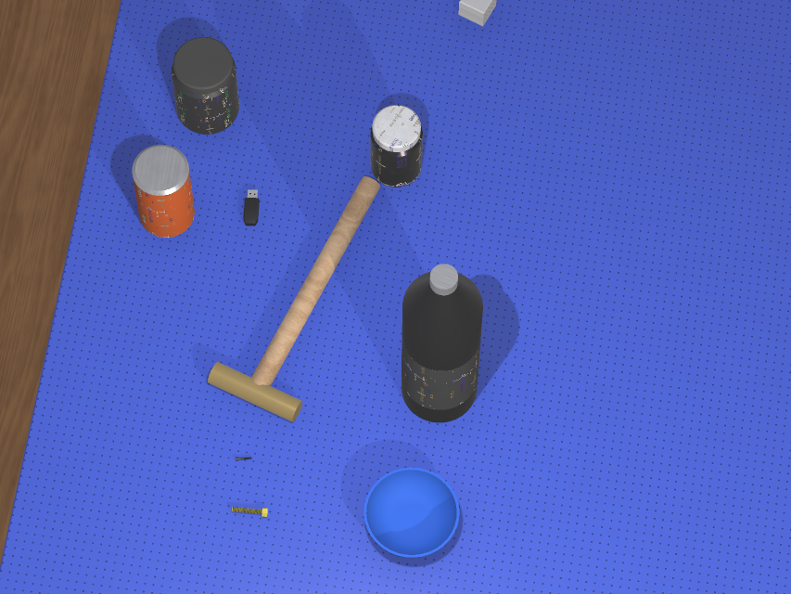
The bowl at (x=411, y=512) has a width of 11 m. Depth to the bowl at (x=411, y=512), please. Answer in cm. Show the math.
11 m can't be right, so I'll go by the picture.
Actual span ≈ 10.7 cm
Edge pixels: (363, 513), (458, 513)
Apparent span = 458 - 363 = 95 px
Focal length ≈ 3040 px
Depth = focal length · actual span / apparent span = 3040 · 10.7 / 95 = 342.4 cm
